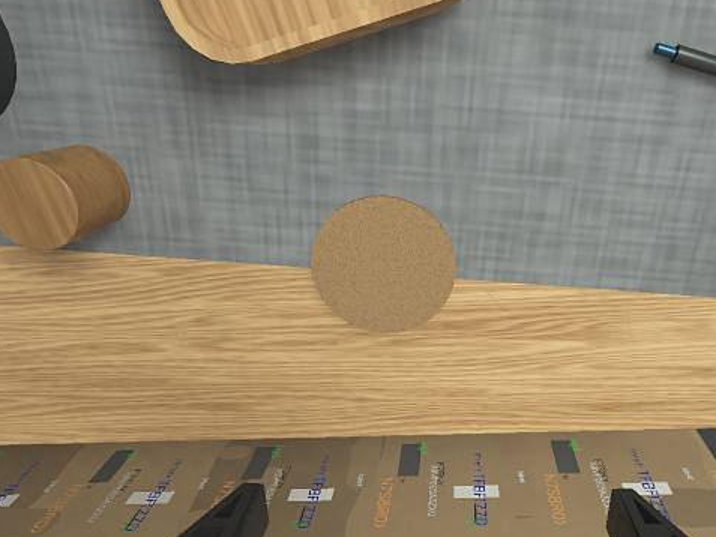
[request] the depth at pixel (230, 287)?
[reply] Pixel (230, 287) has a depth from the camera of 36.2 centimetres.
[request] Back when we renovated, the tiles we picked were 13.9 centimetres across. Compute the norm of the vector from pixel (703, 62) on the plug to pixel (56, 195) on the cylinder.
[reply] Pixel (703, 62) on the plug and pixel (56, 195) on the cylinder are 33.7 centimetres apart.
